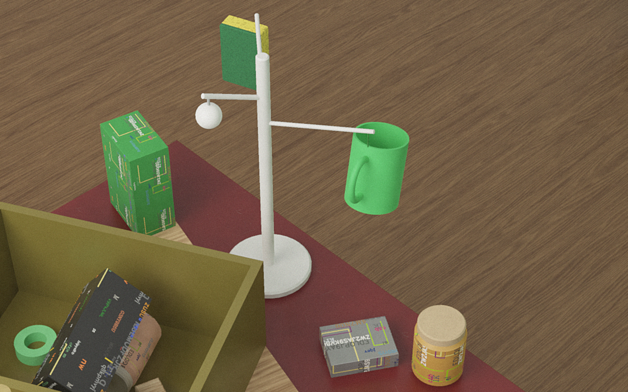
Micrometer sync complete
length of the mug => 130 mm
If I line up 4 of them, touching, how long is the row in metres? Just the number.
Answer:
0.52
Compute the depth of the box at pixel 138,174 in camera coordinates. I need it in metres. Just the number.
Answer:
1.96
